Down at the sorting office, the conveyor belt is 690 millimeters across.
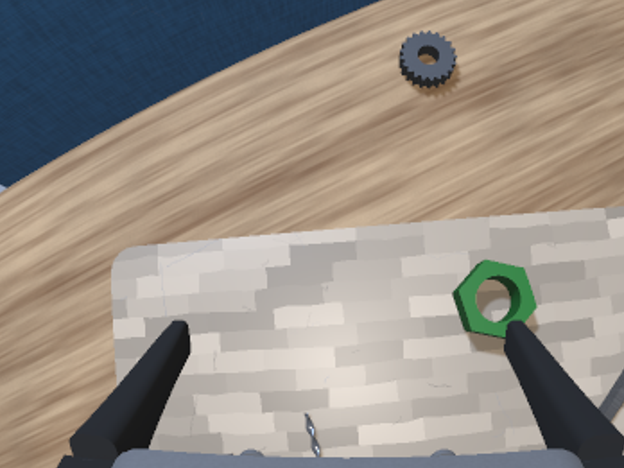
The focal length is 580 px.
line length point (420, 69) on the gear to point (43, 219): 207 millimeters.
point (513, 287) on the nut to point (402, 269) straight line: 52 millimeters.
